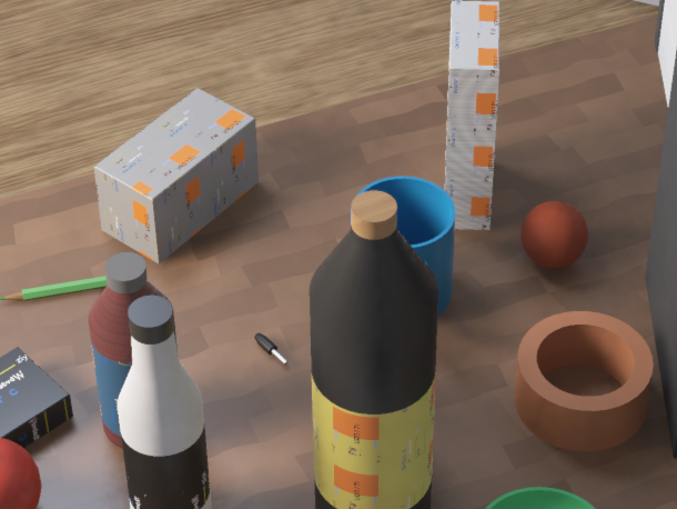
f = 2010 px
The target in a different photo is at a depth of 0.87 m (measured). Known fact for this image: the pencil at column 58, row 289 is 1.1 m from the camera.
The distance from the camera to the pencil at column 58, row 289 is 1.1 m.
